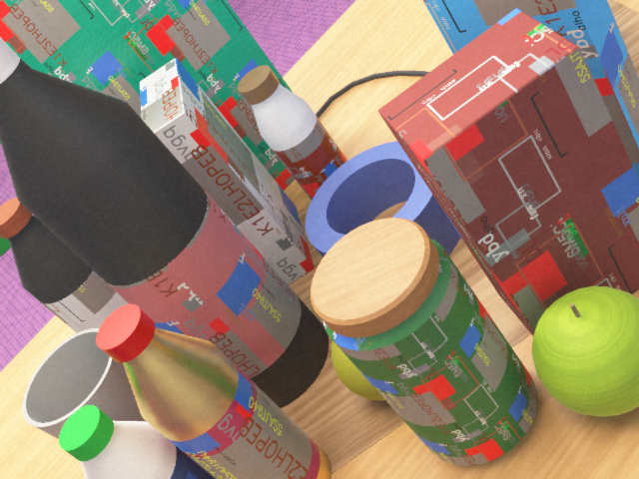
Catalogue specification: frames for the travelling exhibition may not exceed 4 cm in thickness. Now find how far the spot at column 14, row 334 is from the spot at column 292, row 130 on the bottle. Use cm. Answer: 204.5 cm
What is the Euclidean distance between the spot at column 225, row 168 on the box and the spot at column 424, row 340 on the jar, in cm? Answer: 26.1 cm
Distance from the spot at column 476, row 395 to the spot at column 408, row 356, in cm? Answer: 5.6 cm
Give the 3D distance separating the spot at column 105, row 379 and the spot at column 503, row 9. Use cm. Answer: 34.7 cm
